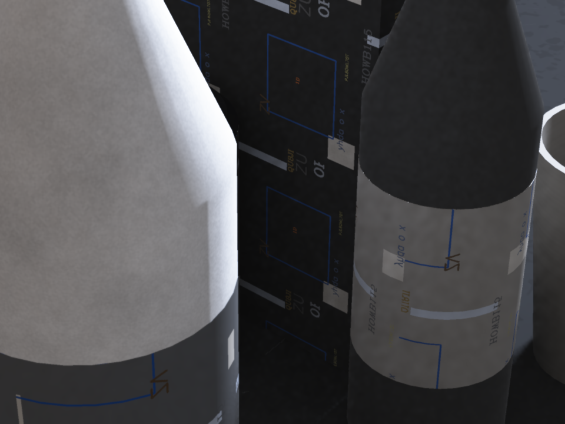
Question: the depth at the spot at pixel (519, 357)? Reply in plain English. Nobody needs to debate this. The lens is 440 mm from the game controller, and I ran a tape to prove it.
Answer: Around 584 mm.

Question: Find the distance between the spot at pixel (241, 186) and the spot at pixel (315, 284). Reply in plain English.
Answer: My estimate is 48 mm.

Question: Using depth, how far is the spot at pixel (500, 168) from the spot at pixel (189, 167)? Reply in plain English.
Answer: It comes to 155 mm.

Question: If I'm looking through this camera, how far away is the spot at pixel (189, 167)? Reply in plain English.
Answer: 334 mm or so.

